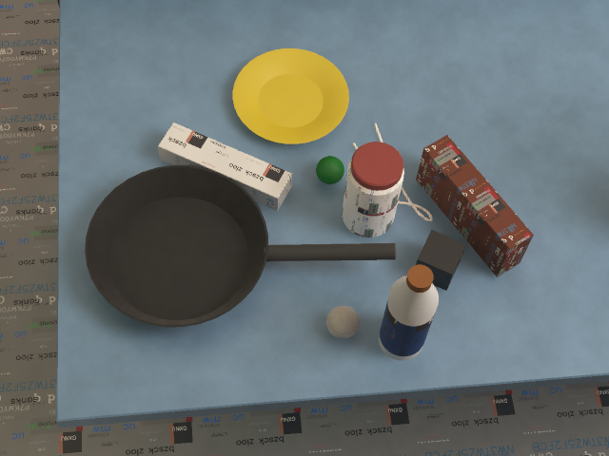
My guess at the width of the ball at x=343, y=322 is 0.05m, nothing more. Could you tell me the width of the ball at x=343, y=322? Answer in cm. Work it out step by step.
Distance from the camera ≈ 137.4 cm
Opposite edges: (331, 311), (354, 333)
Size in the image = sqrt((354 - 331)^2 + (333 - 311)^2) = 32 px
Focal length ≈ 1070 px
Actual size = distance from the camera * size in the image / focal length = 137.4 * 32 / 1070 = 4.1 cm
